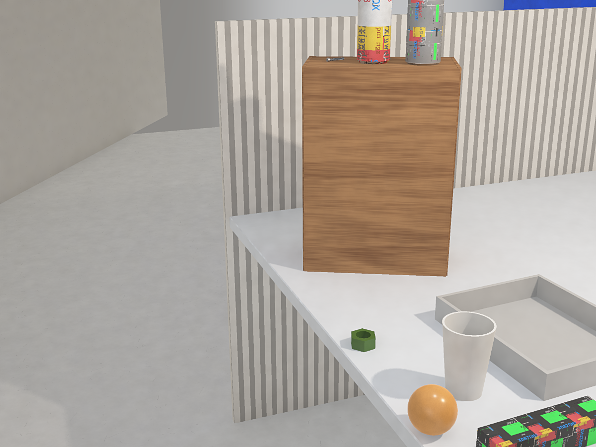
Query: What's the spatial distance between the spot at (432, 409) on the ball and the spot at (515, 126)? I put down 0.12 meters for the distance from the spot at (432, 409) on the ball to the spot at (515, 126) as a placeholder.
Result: About 1.262 meters apart.
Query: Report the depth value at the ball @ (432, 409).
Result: 0.955 meters.
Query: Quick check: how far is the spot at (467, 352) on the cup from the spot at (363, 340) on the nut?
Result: Just about 0.21 meters.
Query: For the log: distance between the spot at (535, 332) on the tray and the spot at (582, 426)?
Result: roughly 0.312 meters
